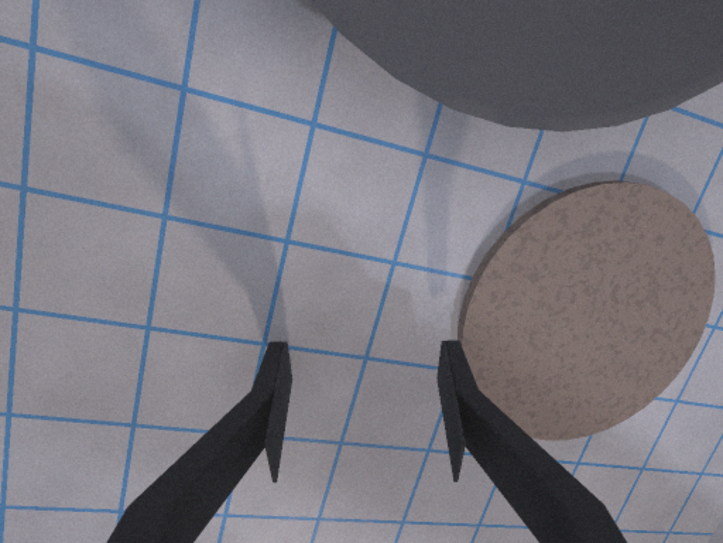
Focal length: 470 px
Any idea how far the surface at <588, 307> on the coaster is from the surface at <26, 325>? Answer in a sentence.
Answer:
Between the surface at <588, 307> on the coaster and the surface at <26, 325>, the distance is 159 millimeters.
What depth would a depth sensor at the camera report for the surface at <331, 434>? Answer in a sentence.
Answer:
The surface at <331, 434> has a depth from the camera of 150 millimeters.
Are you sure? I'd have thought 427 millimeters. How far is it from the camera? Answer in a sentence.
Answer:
Measured from the camera, the surface at <331, 434> is 150 millimeters away.
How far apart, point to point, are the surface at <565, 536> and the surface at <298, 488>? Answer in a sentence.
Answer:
The Euclidean distance from the surface at <565, 536> to the surface at <298, 488> measures 90 millimeters.
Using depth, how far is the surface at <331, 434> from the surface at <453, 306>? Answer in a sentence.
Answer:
Between the surface at <331, 434> and the surface at <453, 306>, the distance is 56 millimeters.
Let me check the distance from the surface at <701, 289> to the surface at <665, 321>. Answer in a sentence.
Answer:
The Euclidean distance from the surface at <701, 289> to the surface at <665, 321> measures 15 millimeters.
